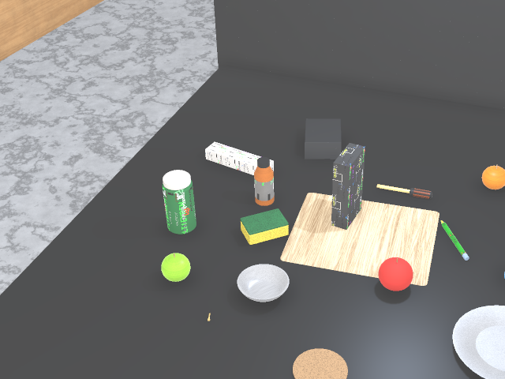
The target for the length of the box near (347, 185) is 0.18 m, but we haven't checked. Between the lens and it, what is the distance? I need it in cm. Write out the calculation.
Actual span ≈ 19.9 cm
Edges: (344, 228), (350, 143)
Apparent span = √((350 − 344)² + (228 − 143)²) = 85 px
Focal length ≈ 740 px
Depth = focal length × actual span ÷ apparent span = 740 × 19.9 ÷ 85 = 173.2 cm
